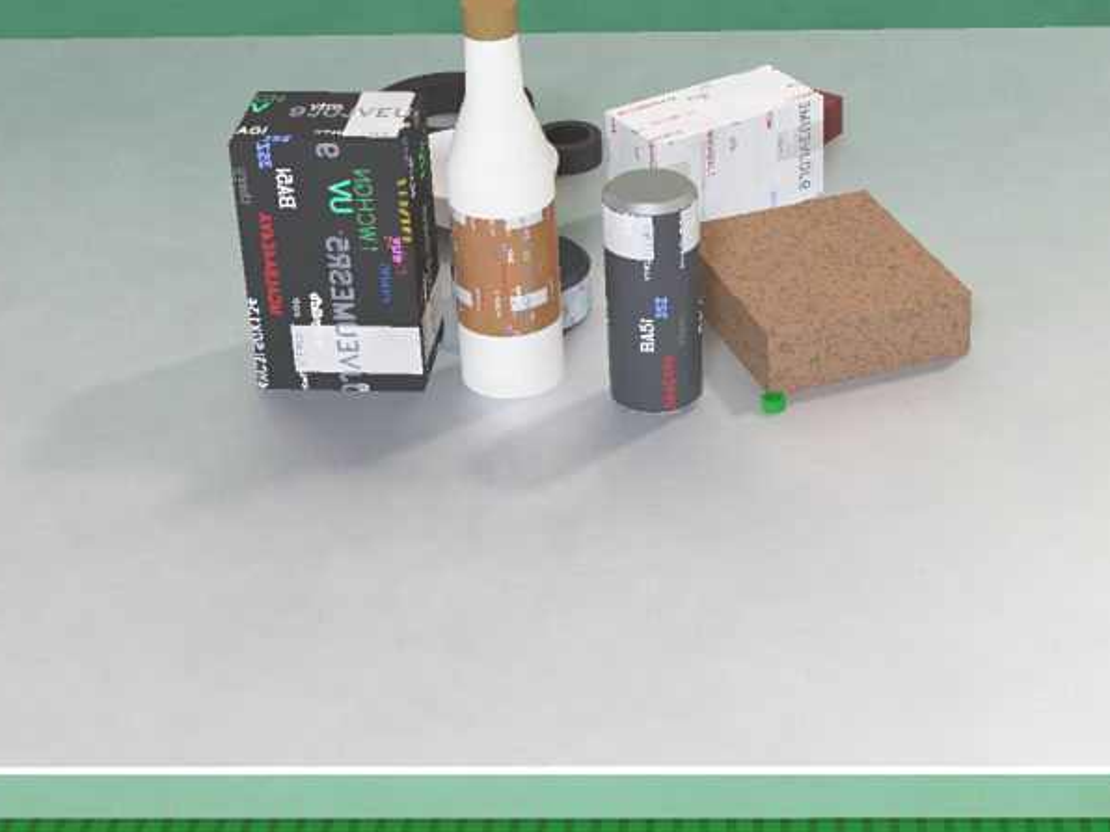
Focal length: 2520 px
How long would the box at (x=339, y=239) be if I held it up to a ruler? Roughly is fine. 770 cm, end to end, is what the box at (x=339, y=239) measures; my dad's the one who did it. About 17 cm, going by the photo. Is 770 cm a typo?
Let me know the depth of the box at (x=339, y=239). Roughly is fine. 141 cm.
